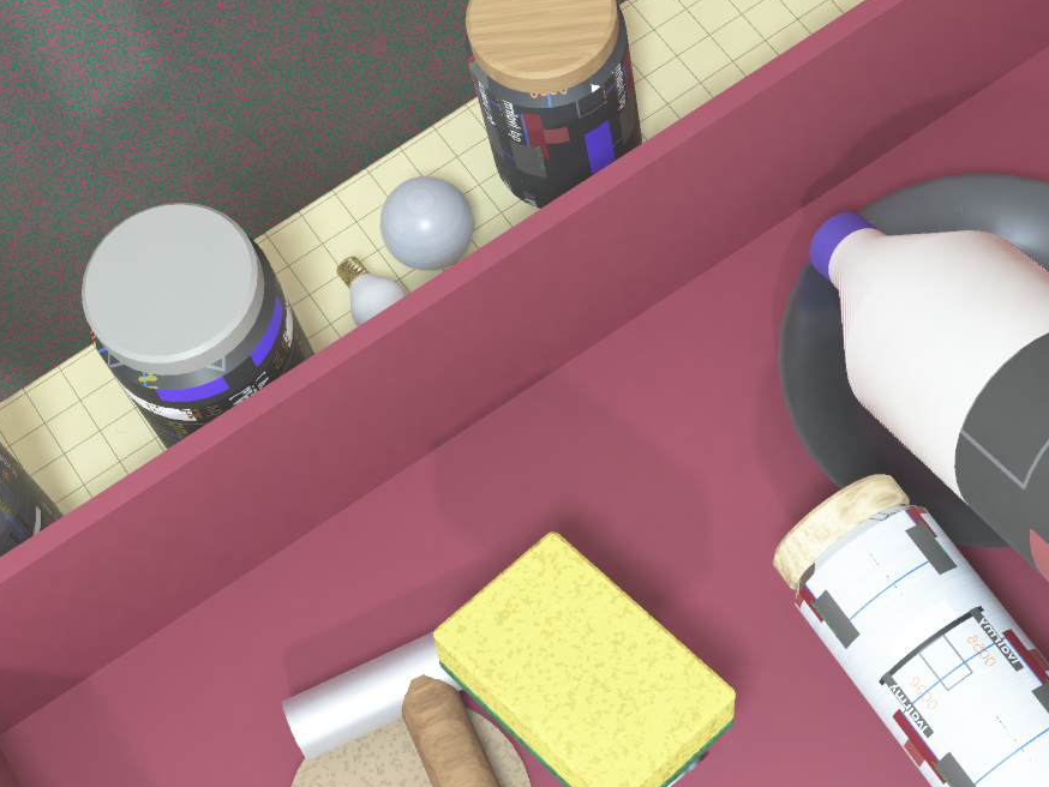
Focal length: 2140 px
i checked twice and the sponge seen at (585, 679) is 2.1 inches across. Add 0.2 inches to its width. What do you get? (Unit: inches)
2.3 inches
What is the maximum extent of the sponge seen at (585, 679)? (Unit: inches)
~3.1 inches
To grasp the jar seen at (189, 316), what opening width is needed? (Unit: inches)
~2.3 inches
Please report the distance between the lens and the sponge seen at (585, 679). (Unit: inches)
~24.6 inches
